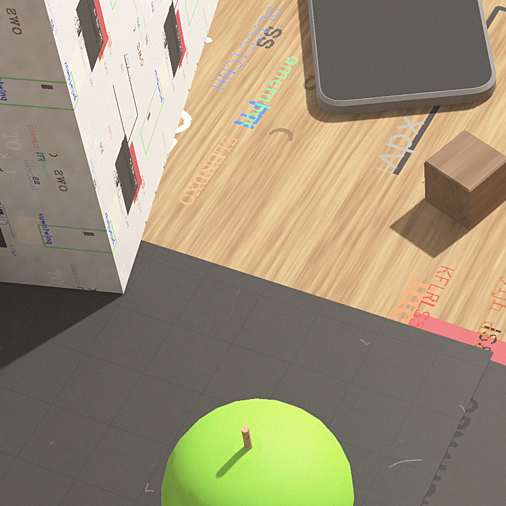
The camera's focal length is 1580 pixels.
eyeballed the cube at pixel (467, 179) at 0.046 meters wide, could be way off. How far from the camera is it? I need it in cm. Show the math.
Actual size ~ 3.5 cm
Endpoints: (432, 155), (501, 202)
Size in the image = sqrt((501 - 432)**2 + (202 - 155)**2) = 83 px
Distance from the camera = focal length * actual size / size in the image = 1580 * 3.5 / 83 = 66.6 cm
